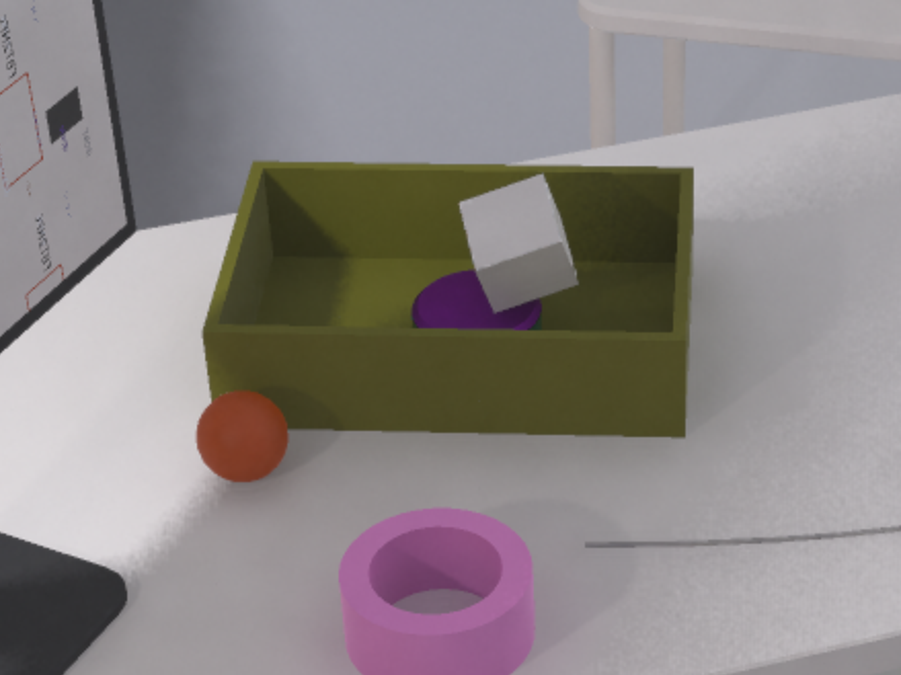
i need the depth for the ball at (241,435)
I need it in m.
1.55 meters
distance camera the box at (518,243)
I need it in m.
1.62 meters
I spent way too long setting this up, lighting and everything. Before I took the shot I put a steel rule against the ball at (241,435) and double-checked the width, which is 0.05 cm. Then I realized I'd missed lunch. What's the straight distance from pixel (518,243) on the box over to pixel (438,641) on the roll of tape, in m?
0.33 meters
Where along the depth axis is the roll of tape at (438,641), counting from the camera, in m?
1.4 meters
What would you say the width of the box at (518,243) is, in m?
0.06 meters
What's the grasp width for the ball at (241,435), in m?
I think there's been a mix-up: it looks like 0.05 meters, not 0.05 cm.
